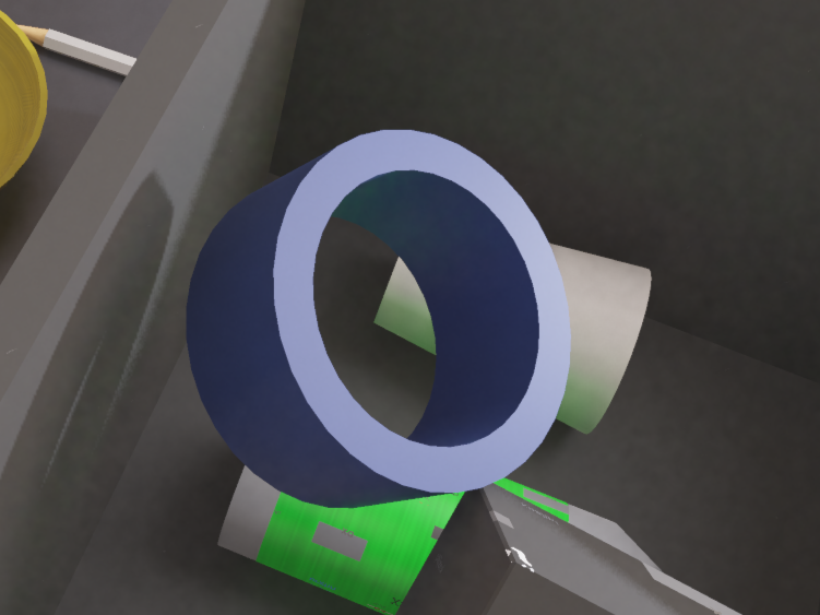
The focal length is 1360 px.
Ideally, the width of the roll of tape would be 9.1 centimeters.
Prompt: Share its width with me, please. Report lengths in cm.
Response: Probably around 10.9 centimeters.

